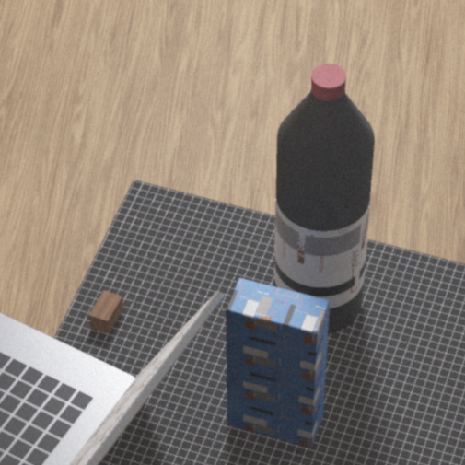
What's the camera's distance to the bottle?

1.71m from the camera.

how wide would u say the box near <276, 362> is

I'd say 0.09m.

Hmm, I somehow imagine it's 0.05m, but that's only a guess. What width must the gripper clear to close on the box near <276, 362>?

0.09m

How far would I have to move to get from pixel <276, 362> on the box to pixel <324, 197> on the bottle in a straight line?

About 0.15m apart.

